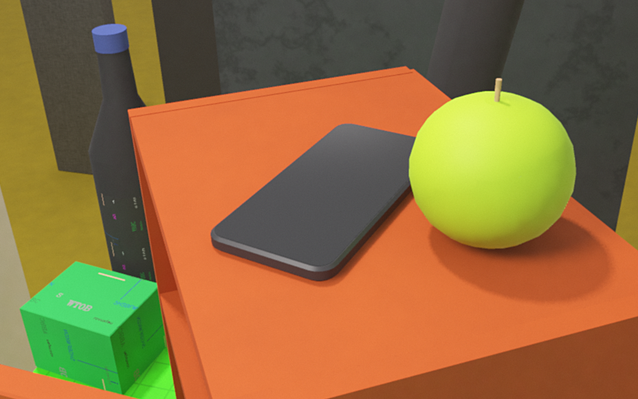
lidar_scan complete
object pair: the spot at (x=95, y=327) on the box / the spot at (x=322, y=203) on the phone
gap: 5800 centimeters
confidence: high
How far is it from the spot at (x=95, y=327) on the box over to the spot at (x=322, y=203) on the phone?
5800 centimeters can't be right. It looks like about 37.1 centimeters.

